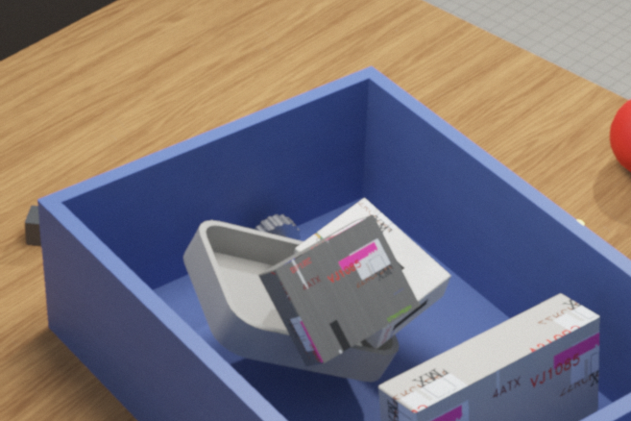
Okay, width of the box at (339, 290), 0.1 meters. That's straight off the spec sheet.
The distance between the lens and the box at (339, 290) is 1.4 meters.
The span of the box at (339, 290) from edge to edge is 0.1 meters.
